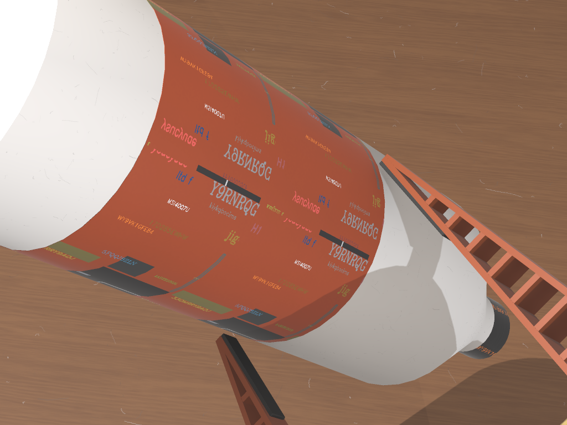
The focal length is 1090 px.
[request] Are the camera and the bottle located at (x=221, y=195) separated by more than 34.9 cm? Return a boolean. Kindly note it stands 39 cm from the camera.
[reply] True
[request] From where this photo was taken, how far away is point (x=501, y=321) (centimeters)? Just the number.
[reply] 61.1
